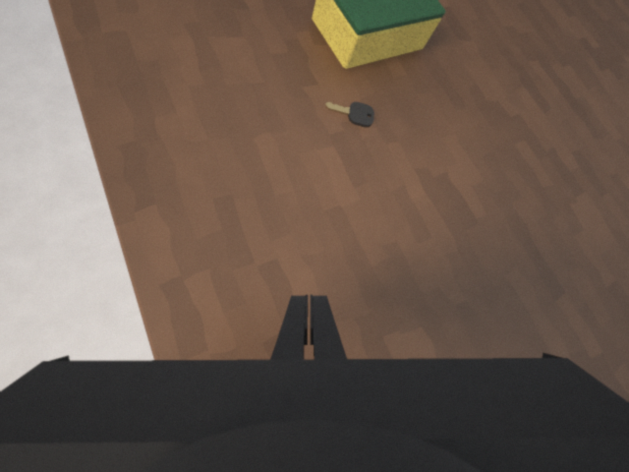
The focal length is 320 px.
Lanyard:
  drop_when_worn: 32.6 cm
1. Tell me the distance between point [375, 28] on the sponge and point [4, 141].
The distance from point [375, 28] on the sponge to point [4, 141] is 102.4 cm.
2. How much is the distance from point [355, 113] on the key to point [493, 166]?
As the crow flies, point [355, 113] on the key to point [493, 166] is 13.2 cm.
